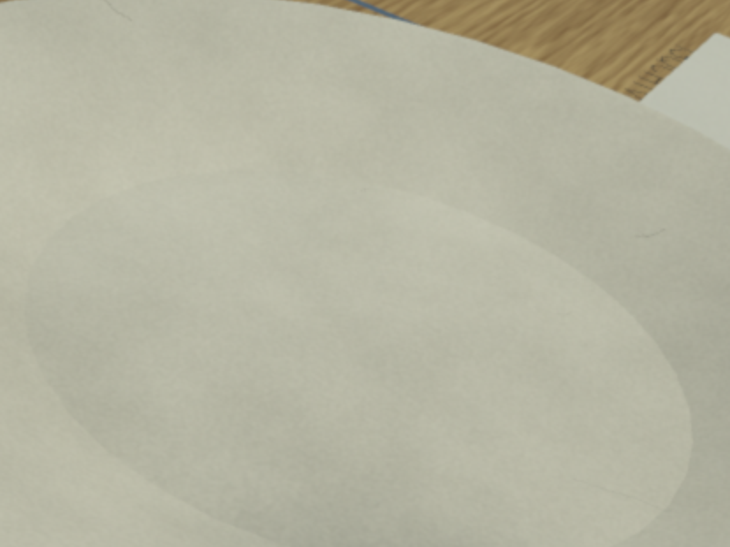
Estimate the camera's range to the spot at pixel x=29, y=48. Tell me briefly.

Somewhere near 11.1 inches.

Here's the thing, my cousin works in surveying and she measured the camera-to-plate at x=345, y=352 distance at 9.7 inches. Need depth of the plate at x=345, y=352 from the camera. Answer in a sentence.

The answer is 9.7 inches.

